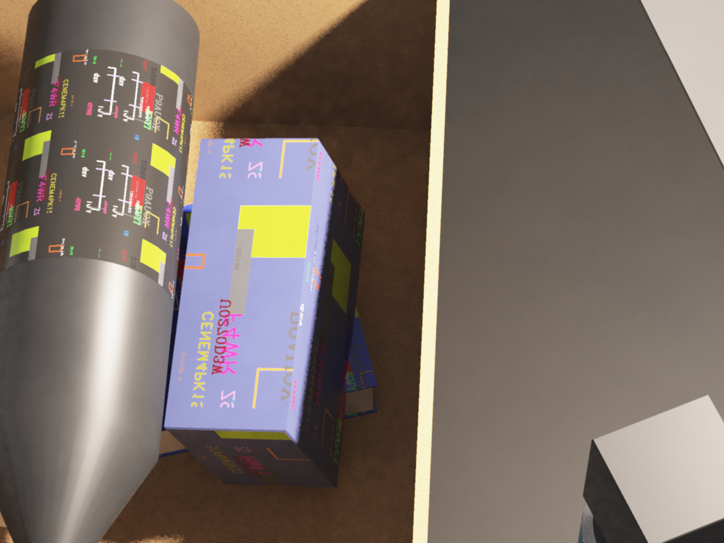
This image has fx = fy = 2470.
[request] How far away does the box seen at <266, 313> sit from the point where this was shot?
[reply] The camera is 47 inches from the box seen at <266, 313>.
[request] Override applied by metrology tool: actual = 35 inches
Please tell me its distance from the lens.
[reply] I'll go with the given 35 inches.
